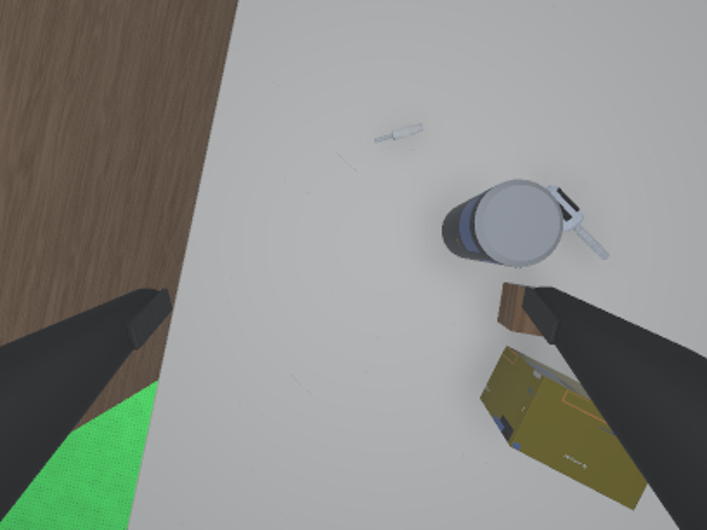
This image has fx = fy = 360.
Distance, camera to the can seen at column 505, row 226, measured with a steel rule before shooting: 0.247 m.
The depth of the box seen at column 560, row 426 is 0.31 m.
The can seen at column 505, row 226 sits 0.247 m from the camera.
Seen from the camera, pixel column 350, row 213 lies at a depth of 0.415 m.
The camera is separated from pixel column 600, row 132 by 0.385 m.
